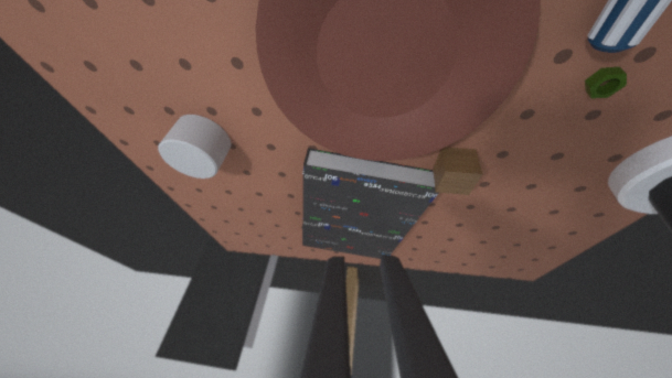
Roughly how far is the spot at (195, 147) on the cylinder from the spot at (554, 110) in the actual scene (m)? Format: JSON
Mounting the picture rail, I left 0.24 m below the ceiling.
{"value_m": 0.277}
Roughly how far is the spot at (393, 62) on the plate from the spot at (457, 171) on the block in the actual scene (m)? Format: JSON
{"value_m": 0.1}
